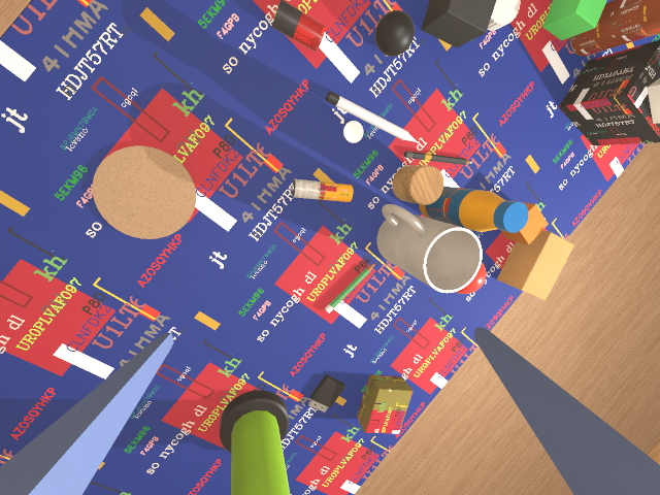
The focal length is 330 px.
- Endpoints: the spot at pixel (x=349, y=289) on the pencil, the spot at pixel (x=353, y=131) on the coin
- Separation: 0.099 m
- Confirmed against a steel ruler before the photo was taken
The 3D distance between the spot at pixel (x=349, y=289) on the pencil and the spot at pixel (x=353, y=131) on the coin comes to 0.099 m.
